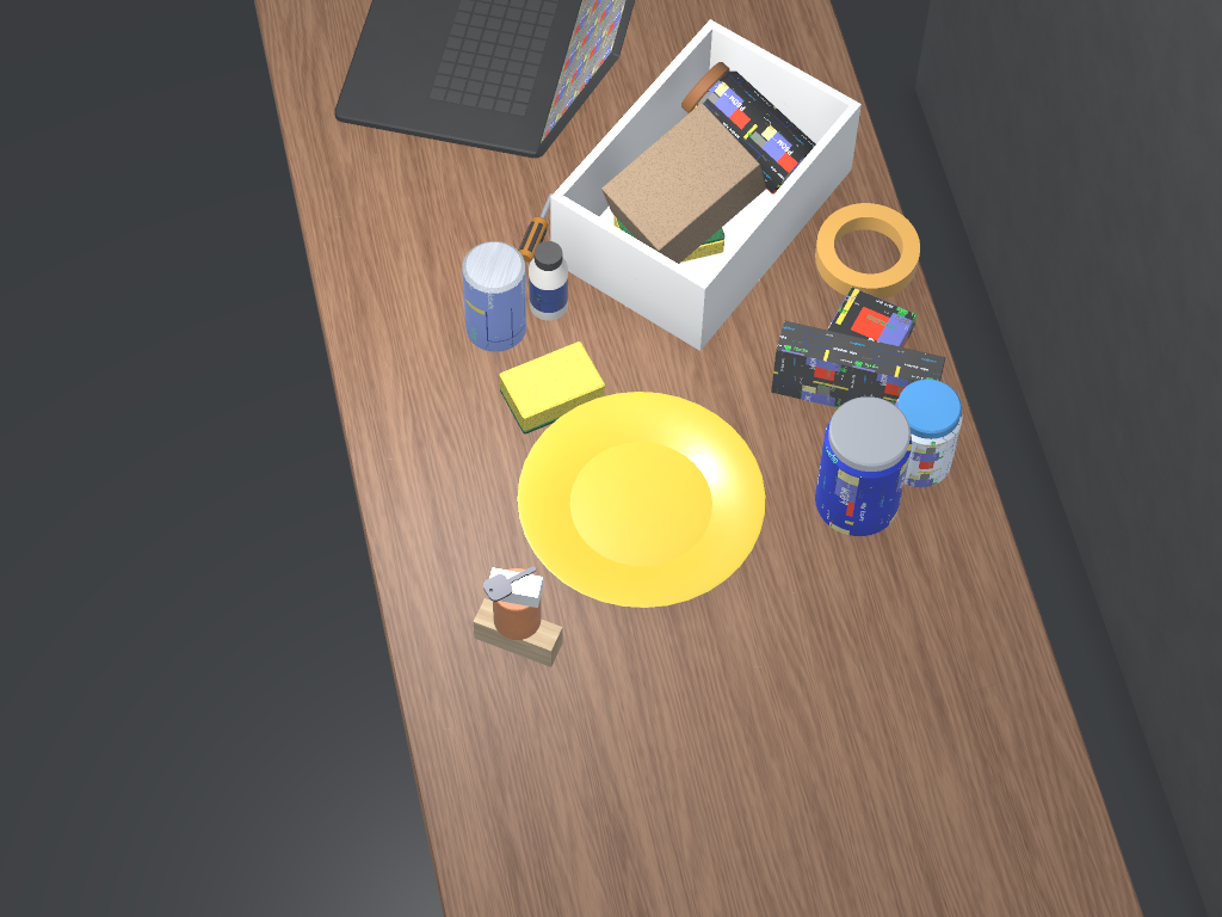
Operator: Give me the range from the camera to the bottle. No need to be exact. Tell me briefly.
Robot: The depth of the bottle is 292 cm.
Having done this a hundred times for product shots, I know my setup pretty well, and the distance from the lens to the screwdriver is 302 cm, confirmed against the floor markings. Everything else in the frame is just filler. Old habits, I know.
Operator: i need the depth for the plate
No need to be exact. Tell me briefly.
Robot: Relative to the camera, the plate sits at a depth of 287 cm.
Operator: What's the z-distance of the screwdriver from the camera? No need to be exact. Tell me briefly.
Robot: Seen from the camera, the screwdriver lies at a depth of 302 cm.
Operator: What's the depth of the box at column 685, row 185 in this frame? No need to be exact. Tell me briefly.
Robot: The box at column 685, row 185 is at a depth of 293 cm.
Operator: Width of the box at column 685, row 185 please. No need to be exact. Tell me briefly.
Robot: Edge to edge, the box at column 685, row 185 spans 15 cm.
